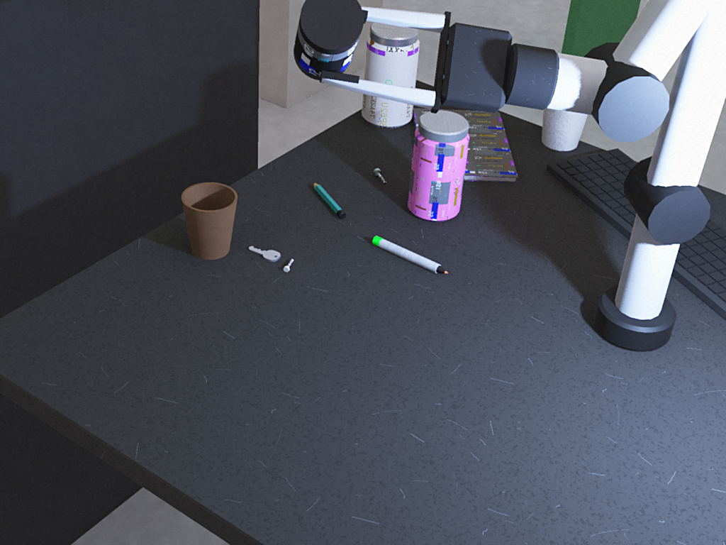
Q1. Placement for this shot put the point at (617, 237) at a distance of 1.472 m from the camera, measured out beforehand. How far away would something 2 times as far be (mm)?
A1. 2944 mm

